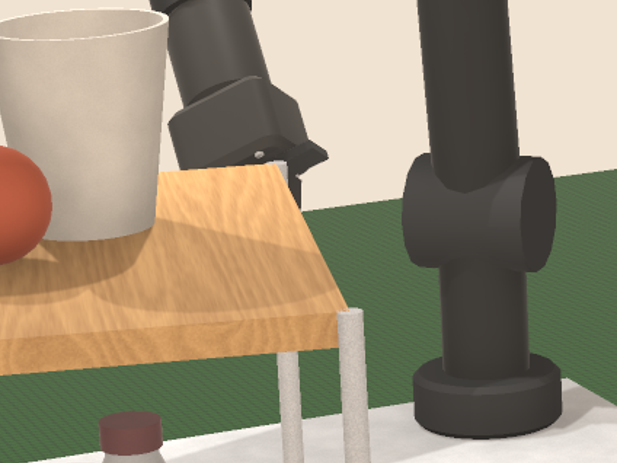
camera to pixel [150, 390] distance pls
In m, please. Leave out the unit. 5.28
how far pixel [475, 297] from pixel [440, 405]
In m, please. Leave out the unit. 0.07
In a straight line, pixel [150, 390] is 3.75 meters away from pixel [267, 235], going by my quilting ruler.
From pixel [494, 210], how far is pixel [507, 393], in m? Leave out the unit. 0.12
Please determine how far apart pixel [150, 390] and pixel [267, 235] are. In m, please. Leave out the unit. 3.75
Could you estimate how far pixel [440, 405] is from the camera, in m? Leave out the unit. 2.06
